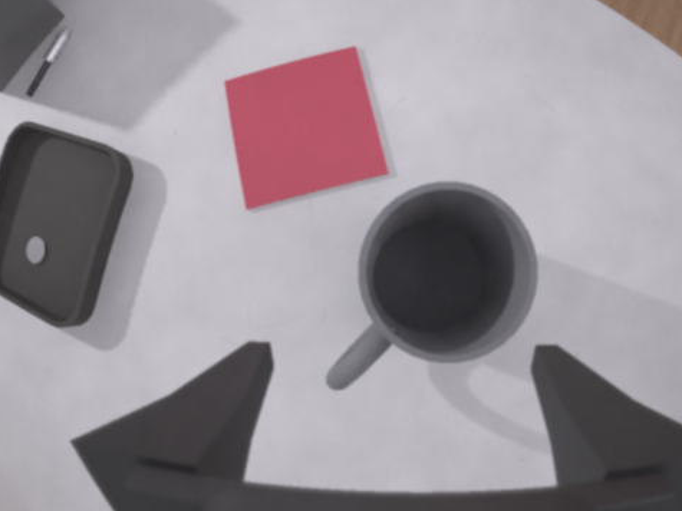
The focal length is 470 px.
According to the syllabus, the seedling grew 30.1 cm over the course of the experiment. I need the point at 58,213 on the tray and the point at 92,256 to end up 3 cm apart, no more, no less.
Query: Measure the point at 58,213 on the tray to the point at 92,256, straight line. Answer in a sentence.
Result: Going straight from the point at 58,213 on the tray to the point at 92,256 covers 5.4 cm.
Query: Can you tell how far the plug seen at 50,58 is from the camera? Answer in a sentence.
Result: The plug seen at 50,58 is at a depth of 28.4 cm.
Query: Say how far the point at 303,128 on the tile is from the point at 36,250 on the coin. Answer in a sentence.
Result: The segment joining the point at 303,128 on the tile and the point at 36,250 on the coin has a length of 20.2 cm.
